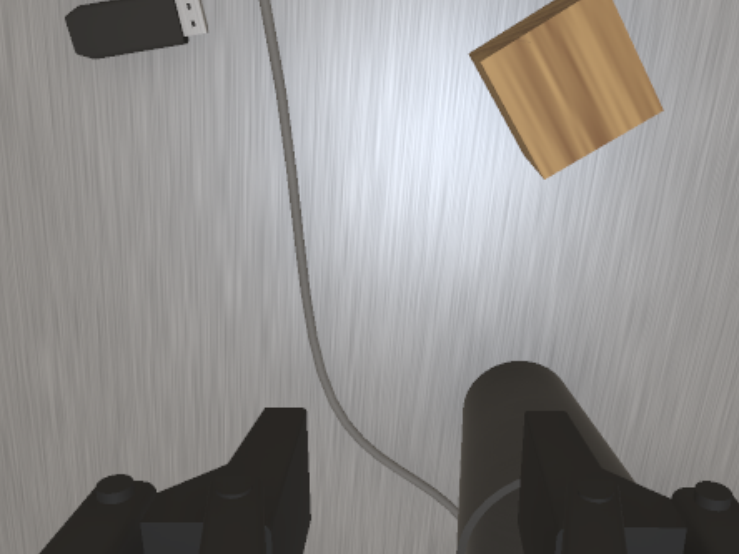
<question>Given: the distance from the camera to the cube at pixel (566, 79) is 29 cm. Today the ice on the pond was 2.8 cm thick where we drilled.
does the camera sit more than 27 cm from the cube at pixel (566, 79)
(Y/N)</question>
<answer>Y</answer>
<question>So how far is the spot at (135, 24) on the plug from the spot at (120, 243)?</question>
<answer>10 cm</answer>
